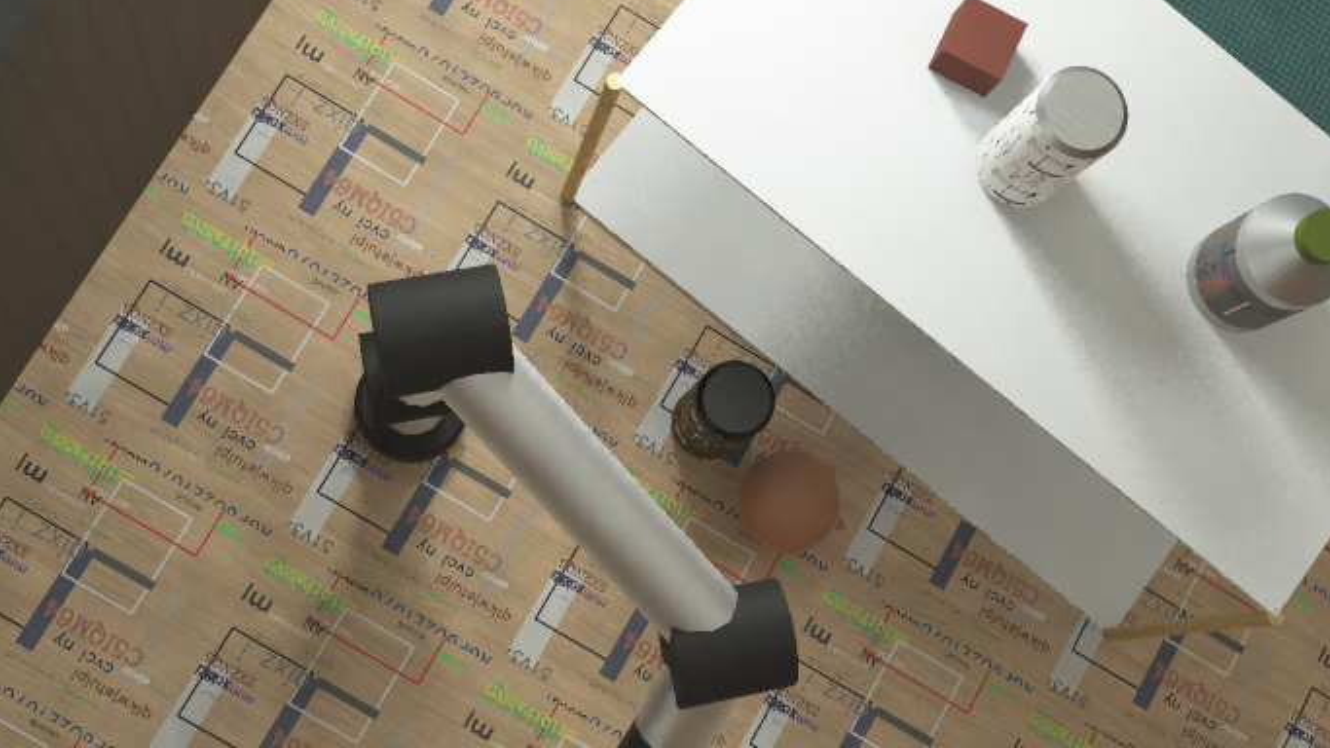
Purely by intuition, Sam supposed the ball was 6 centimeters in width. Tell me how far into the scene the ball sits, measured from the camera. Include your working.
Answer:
True span: about 7.0 cm
Edge pixels: (738, 501), (840, 501)
Apparent span = 840 - 738 = 102 px
Focal length: about 2290 px
Distance = focal length * true span / apparent span = 2290 * 7.0 / 102 = 157.2 cm
